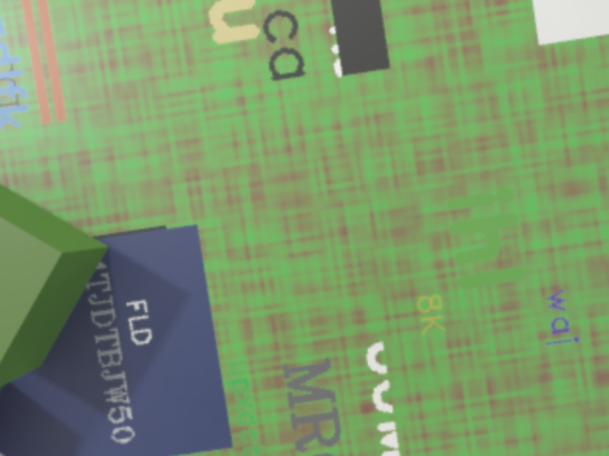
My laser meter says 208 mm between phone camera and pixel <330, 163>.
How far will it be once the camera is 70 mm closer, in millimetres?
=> Going by the figure you gave, it's 138 mm.
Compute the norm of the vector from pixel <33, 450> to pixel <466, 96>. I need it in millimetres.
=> Straight line: 147 mm.
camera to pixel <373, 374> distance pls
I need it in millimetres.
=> That's 208 mm.
